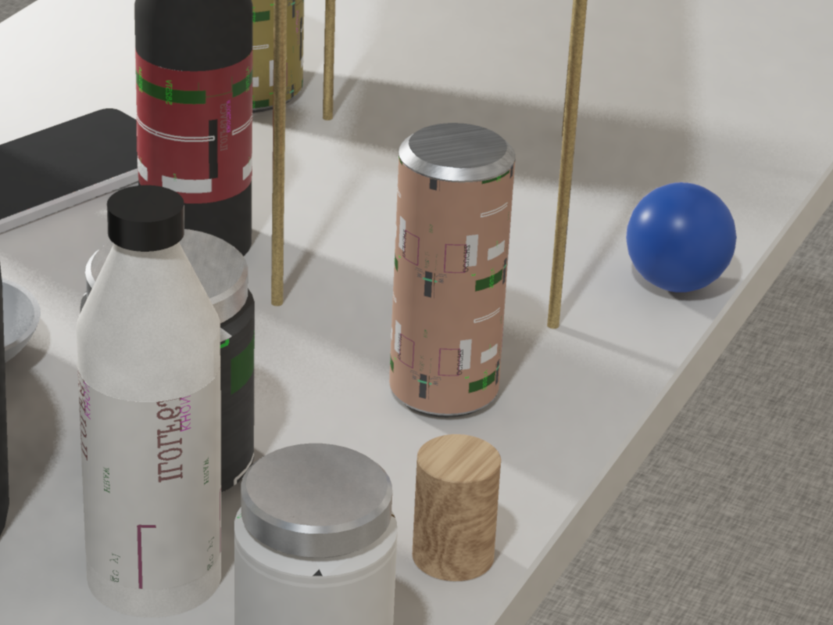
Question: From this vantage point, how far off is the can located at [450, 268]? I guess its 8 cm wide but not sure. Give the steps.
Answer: True size: about 5.2 cm
Endpoints: (394, 266), (506, 273)
Size in the image = sqrt((506 - 394)^2 + (273 - 266)^2) = 112 px
Focal length: about 2290 px
Distance = focal length * true size / size in the image = 2290 * 5.2 / 112 = 106.3 cm
